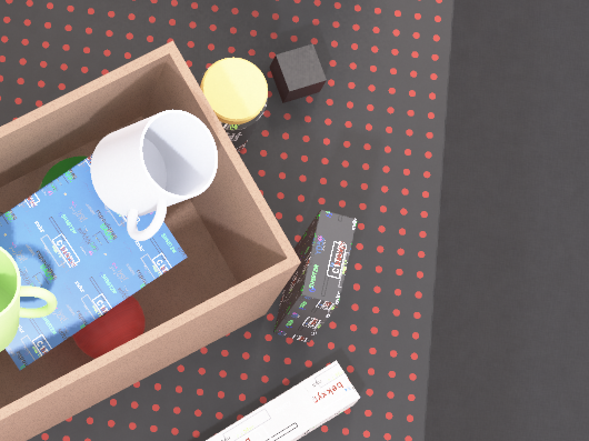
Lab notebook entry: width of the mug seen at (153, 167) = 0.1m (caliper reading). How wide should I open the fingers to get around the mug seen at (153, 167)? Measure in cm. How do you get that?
Actual size = 10.0 cm, as given
There's nothing to calculate: the width is 10.0 cm.
